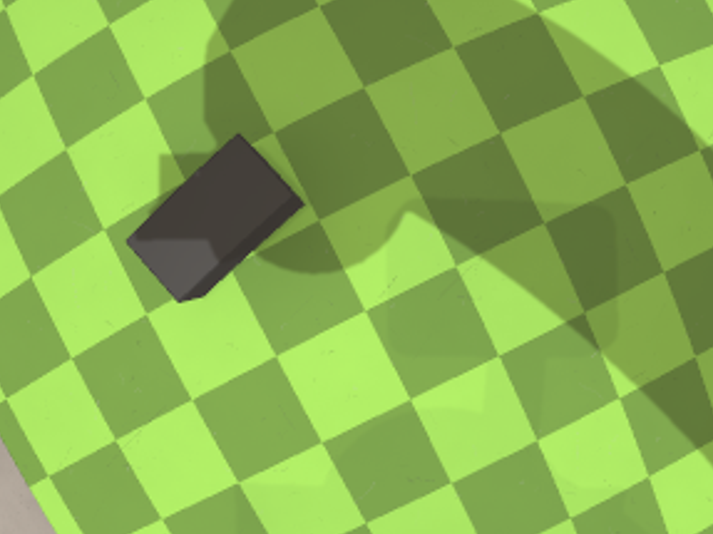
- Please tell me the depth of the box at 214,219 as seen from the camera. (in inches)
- 9.9 in.
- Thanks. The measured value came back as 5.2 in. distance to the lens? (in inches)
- 5.2 in.
